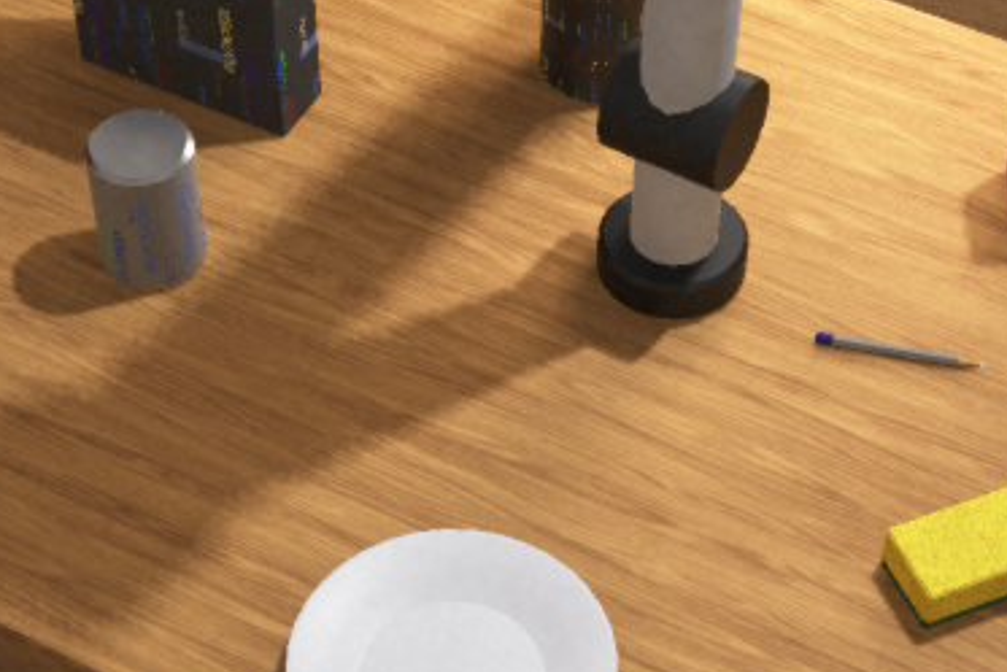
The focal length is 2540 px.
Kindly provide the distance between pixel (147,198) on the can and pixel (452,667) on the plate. 39 cm
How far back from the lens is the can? 170 cm
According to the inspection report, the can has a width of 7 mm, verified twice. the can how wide I think there's been a mix-up: it looks like 7 cm, not 7 mm.
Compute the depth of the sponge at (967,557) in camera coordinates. 157 cm
